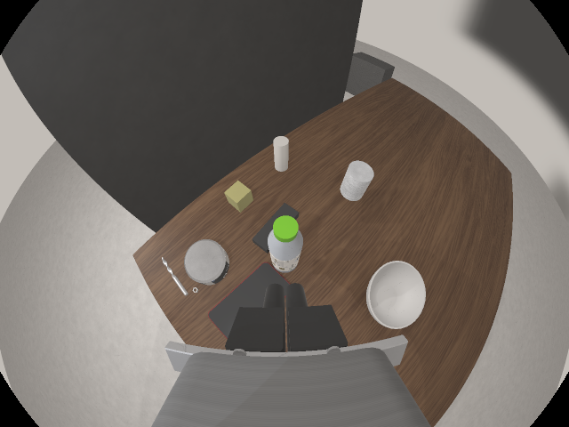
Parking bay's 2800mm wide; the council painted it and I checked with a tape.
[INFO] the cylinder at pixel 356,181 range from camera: 380mm.
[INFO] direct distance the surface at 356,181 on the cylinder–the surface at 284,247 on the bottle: 218mm.
